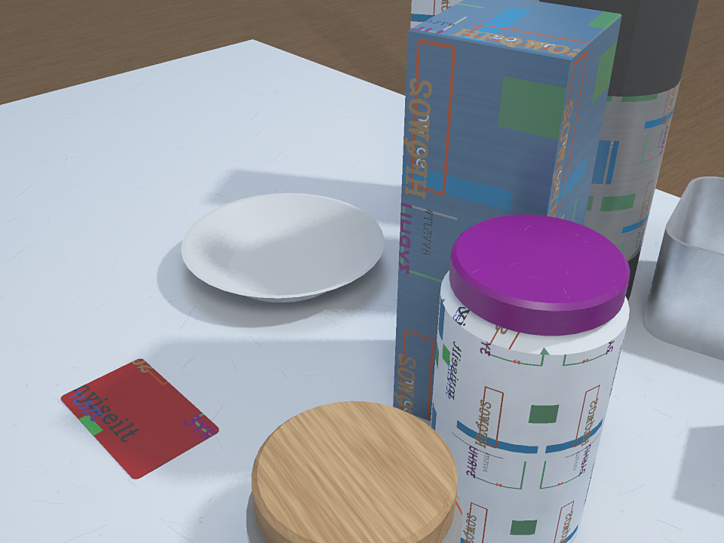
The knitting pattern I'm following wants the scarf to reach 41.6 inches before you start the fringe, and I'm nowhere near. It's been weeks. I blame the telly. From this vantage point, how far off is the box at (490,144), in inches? The camera is 13.9 inches from the box at (490,144).
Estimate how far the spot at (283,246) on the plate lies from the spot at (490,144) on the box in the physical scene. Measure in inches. About 11.1 inches apart.
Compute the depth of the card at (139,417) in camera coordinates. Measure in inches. Around 18 inches.
